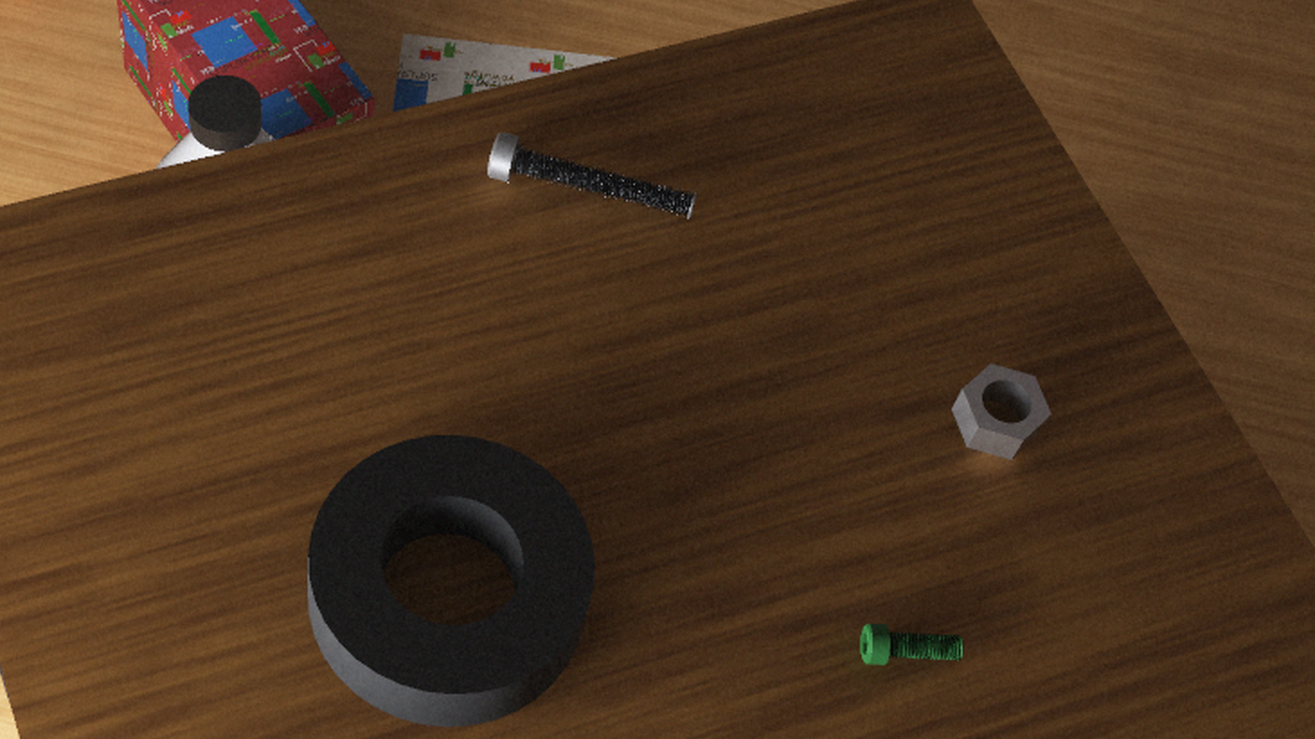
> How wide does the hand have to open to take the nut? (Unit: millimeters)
24 millimetres
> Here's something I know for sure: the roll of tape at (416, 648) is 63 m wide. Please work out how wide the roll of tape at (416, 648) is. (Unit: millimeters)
It looks closer to 63 millimetres, so I'd double-check that 63 m.
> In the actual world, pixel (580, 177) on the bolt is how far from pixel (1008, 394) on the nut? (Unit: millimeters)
121 millimetres
